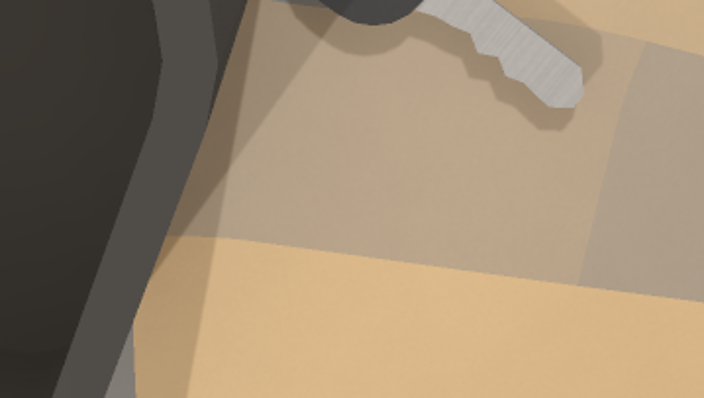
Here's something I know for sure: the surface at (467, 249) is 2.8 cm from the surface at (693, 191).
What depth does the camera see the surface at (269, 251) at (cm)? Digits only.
13.7
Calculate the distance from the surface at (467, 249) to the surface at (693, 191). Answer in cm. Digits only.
2.8
